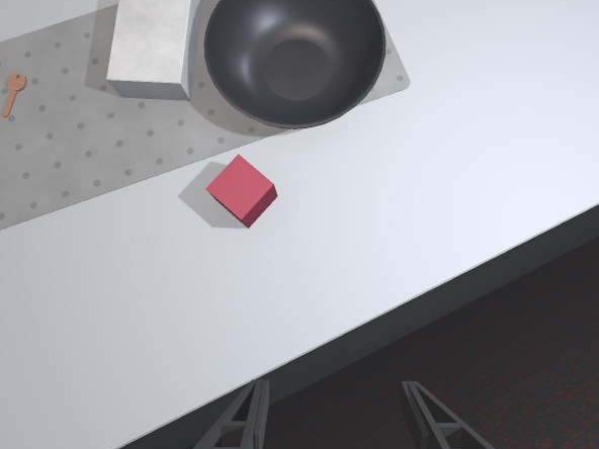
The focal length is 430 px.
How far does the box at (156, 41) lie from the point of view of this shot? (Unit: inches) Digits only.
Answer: 17.2
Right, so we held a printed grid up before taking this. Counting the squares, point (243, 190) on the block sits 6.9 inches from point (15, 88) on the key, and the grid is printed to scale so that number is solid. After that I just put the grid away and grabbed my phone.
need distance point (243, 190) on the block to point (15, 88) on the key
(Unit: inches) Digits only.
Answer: 6.9
